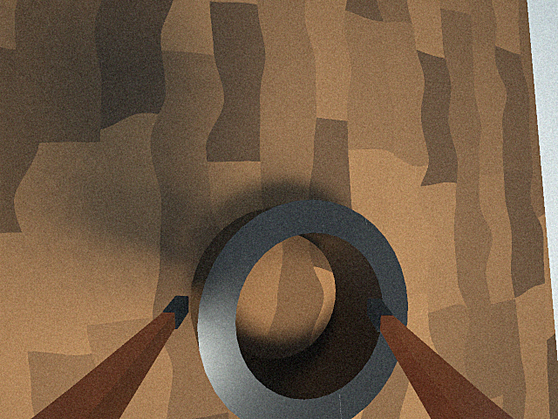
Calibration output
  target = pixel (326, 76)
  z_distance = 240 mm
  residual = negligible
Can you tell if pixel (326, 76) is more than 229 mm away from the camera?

yes

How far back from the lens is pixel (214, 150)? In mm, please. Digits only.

207

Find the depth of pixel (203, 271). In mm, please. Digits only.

167

